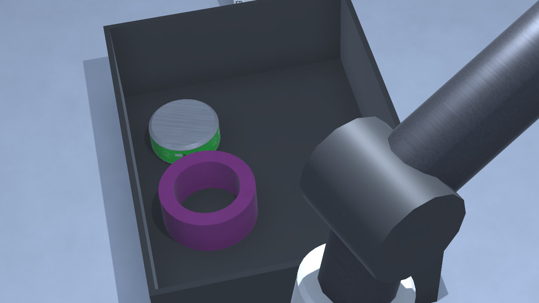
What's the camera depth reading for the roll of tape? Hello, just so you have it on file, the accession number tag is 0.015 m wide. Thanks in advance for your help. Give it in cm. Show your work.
Physical span ≈ 10.7 cm
Edges: (161, 207), (256, 193)
Span in pixels = sqrt((256 - 161)^2 + (207 - 193)^2) = 96 px
Focal length ≈ 1060 px
Depth = focal length * physical span / span in pixels = 1060 * 10.7 / 96 = 118.1 cm
